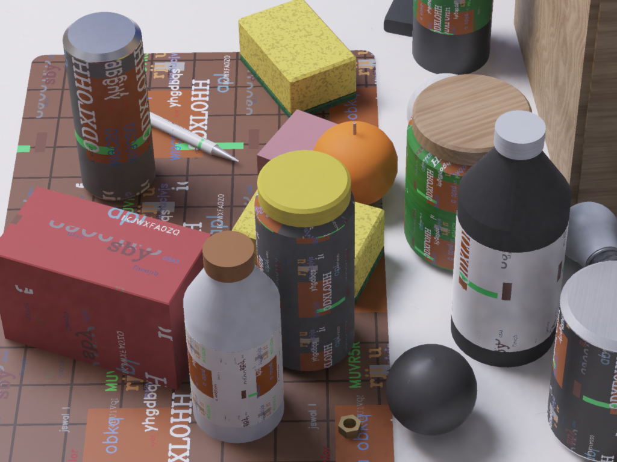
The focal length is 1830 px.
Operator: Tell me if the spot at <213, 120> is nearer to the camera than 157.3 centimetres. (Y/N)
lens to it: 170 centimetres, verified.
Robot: N
